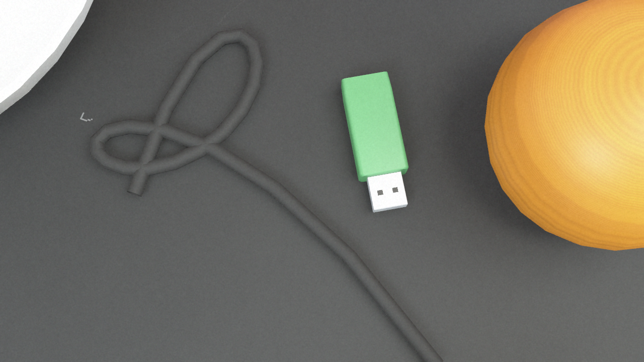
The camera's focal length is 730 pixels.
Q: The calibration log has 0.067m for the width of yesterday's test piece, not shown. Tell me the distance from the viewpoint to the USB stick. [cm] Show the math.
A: True size: about 1.8 cm
Endpoints: (352, 147), (402, 137)
Size in pixels = sqrt((402 - 352)^2 + (147 - 137)^2) = 51 px
Depth = focal length * true size / size in pixels = 730 * 1.8 / 51 = 25.8 cm
